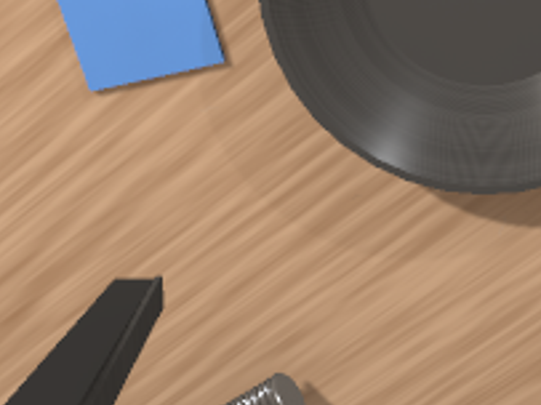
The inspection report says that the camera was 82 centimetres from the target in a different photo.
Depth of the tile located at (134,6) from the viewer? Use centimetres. 37.1 centimetres.
